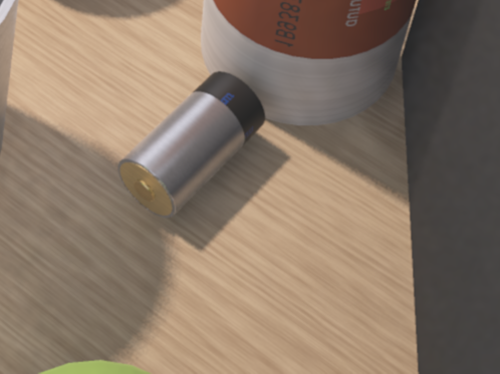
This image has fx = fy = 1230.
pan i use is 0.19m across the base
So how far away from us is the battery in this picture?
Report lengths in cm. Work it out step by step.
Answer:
Actual span ≈ 2.5 cm
Opposite edges: (167, 117), (218, 168)
Span in the image = √((218 − 167)² + (168 − 117)²) = 72 px
Distance = focal length × actual span / span in the image = 1230 × 2.5 / 72 = 42.7 cm
